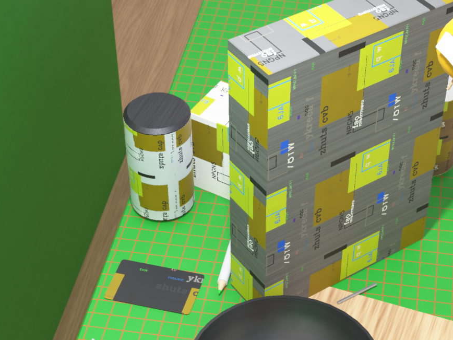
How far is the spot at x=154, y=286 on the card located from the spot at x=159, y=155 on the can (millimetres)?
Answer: 127 millimeters
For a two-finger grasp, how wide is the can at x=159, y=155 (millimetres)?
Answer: 64 millimeters
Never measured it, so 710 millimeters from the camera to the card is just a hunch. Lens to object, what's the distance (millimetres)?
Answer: 1034 millimeters
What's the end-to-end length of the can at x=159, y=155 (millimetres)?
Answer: 133 millimeters
